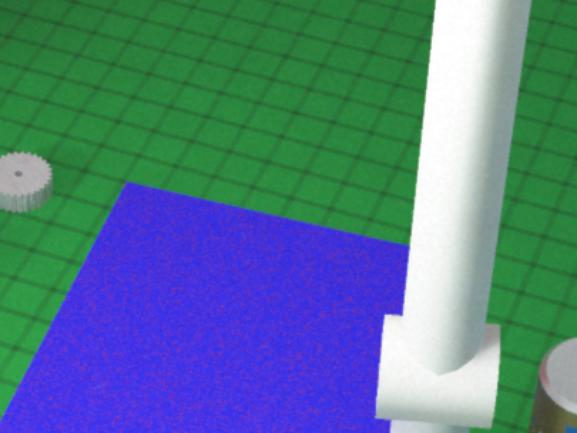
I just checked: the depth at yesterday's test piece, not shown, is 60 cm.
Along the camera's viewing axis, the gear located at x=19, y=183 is 163.6 cm out.
